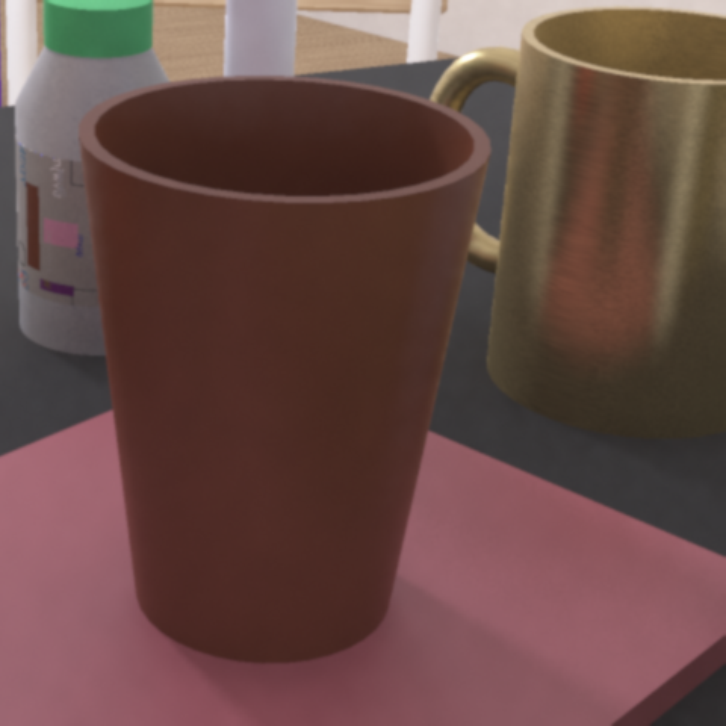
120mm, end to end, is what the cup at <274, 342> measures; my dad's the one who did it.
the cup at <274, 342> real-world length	120mm
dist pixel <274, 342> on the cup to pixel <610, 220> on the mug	163mm
